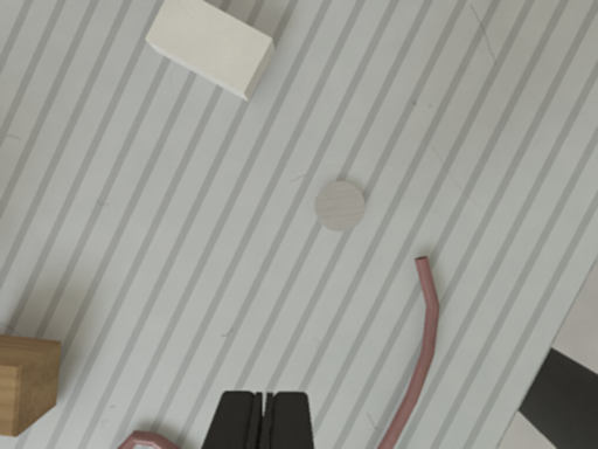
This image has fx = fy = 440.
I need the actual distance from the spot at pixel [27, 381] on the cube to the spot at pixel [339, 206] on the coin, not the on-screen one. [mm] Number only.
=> 146
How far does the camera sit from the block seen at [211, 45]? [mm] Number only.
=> 176
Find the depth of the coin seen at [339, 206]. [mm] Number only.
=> 191
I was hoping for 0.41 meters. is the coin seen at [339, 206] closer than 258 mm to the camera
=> Yes
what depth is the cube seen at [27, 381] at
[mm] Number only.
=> 174
